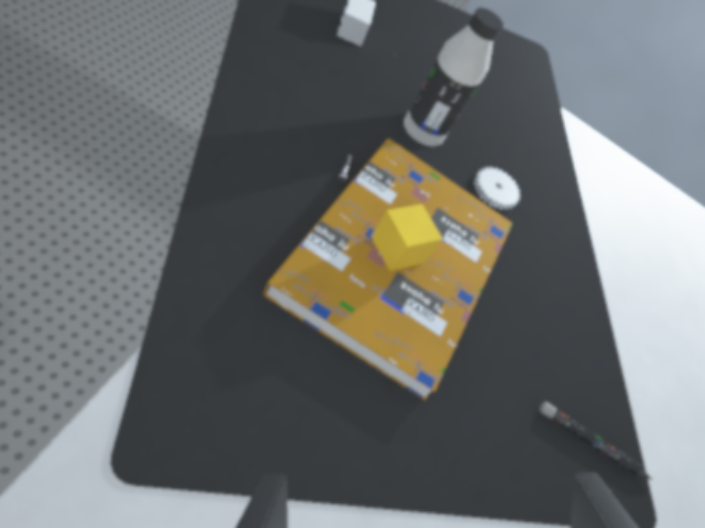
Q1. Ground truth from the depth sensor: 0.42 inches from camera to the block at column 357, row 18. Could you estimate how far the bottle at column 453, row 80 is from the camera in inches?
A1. 22.5 inches

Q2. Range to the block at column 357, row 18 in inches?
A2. About 26.4 inches, going by the photo. Is 0.42 inches a typo?

